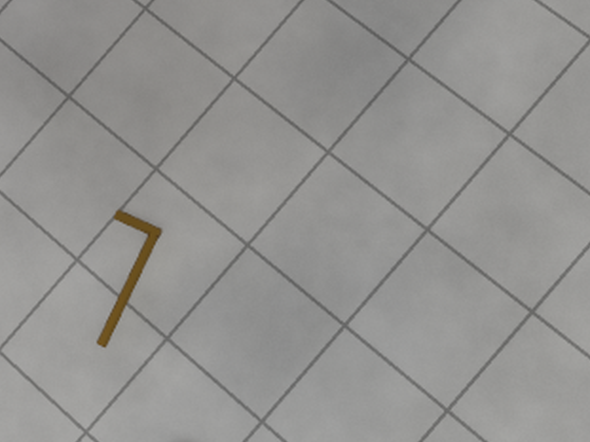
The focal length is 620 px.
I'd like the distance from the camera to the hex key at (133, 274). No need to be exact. 27cm
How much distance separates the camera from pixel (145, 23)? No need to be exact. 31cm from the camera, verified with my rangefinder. 31cm
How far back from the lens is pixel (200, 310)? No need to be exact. 28cm
